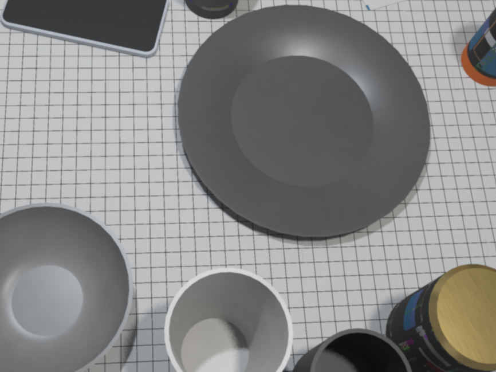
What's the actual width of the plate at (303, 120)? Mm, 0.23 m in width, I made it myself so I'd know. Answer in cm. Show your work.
Physical size ~ 23.0 cm, as given
Answer: 23.0 cm
